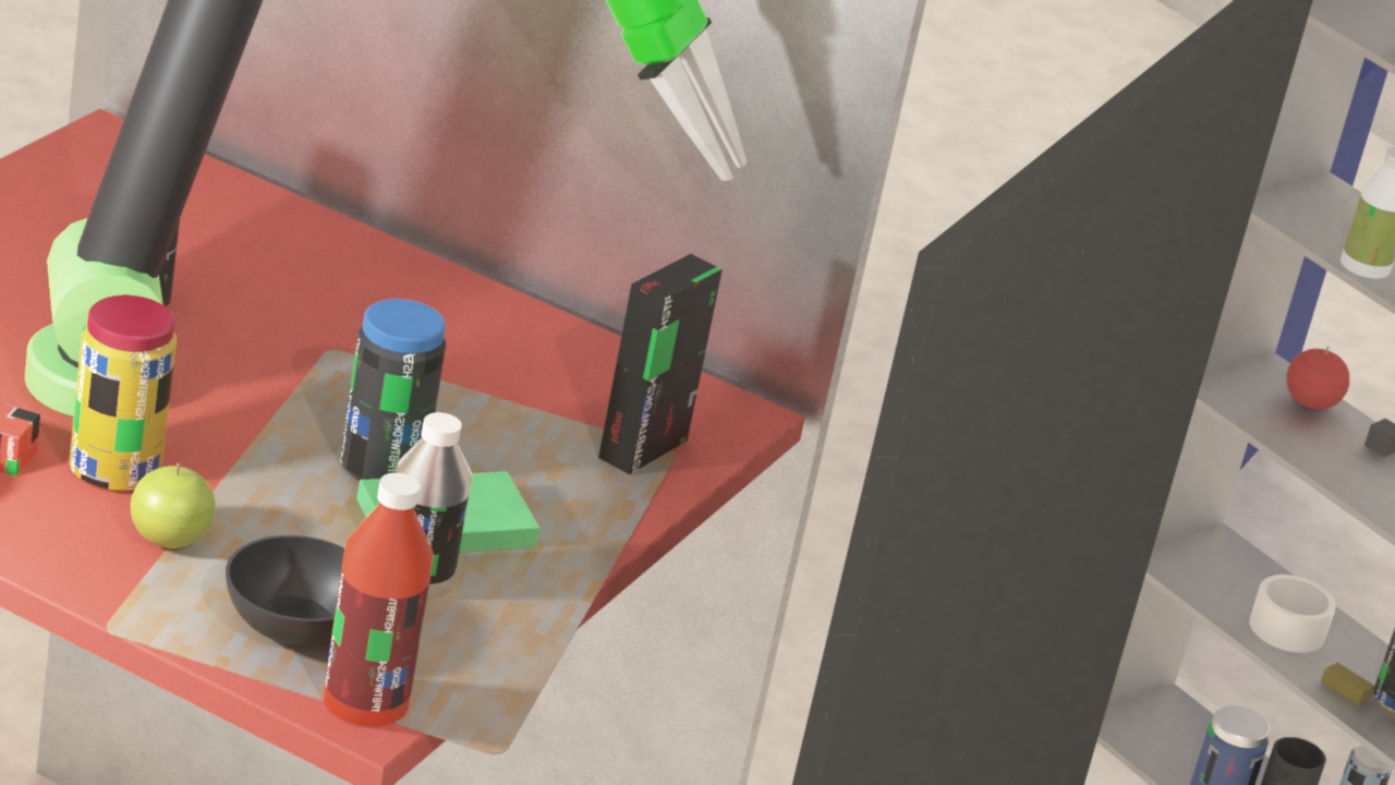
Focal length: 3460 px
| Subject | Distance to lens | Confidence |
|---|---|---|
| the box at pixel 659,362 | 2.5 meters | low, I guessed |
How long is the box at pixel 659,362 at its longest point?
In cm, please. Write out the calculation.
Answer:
Depth ~ 301.5 cm
Edge pixels: (637, 468), (680, 258)
Size in pixels = sqrt((680 - 637)**2 + (468 - 258)**2) = 214 px
Real size = depth * size in pixels / focal length = 301.5 * 214 / 3460 = 18.6 cm
